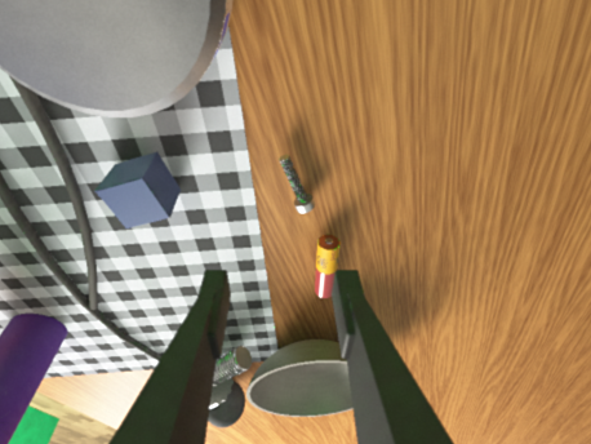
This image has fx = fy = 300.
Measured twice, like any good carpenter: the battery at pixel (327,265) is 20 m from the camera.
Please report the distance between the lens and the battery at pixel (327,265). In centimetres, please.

I think there's been a mix-up: it looks like 20 cm, not 20 m.

